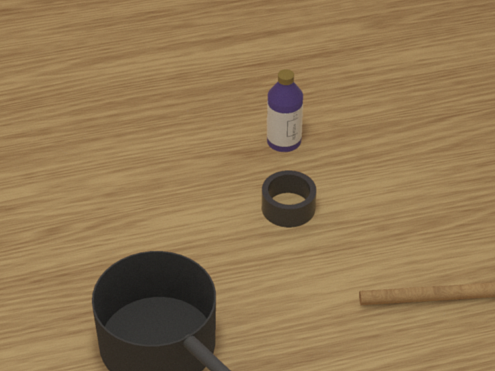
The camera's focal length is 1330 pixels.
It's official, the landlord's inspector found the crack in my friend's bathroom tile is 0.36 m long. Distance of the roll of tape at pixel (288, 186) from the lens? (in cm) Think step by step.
True size ≈ 9.6 cm
Endpoints: (261, 199), (315, 199)
Size in the image = 315 − 261 = 54 px
Depth = focal length × true size / size in the image = 1330 × 9.6 / 54 = 236.4 cm
